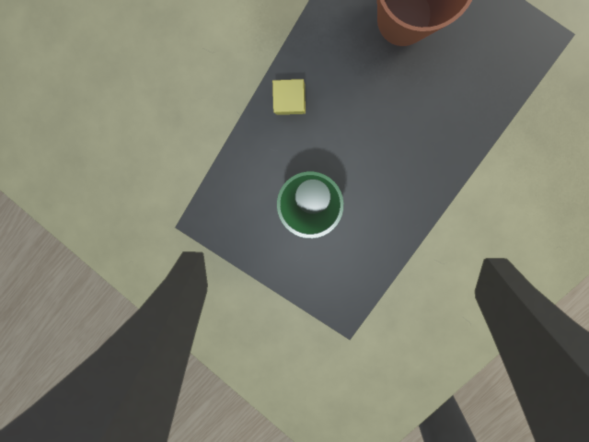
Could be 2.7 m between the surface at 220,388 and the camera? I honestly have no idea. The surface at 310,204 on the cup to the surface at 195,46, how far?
roughly 0.222 m

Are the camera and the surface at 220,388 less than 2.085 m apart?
yes

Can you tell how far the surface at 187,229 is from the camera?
roughly 0.498 m

